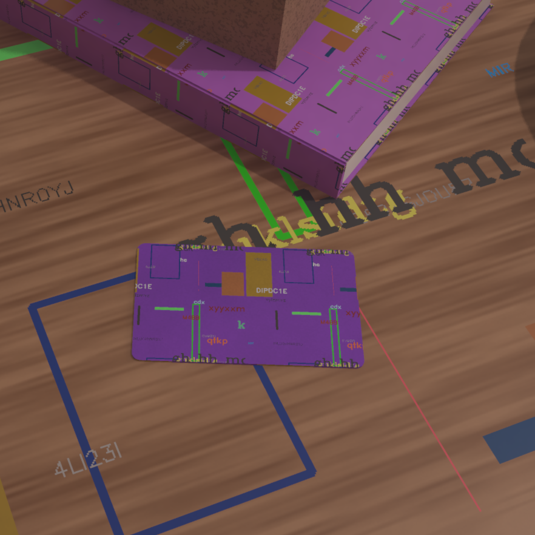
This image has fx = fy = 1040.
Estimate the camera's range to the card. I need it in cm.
Roughly 39.7 cm.
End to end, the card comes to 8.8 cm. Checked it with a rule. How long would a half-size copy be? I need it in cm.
4.4 cm.
